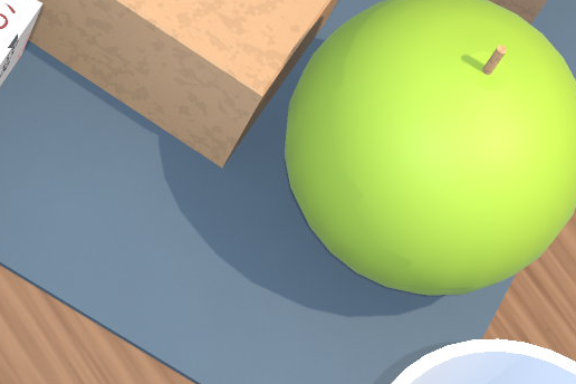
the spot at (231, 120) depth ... 698 mm
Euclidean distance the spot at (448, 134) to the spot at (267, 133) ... 83 mm
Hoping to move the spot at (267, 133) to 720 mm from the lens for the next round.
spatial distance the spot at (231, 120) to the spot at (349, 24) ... 41 mm
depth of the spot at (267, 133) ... 726 mm
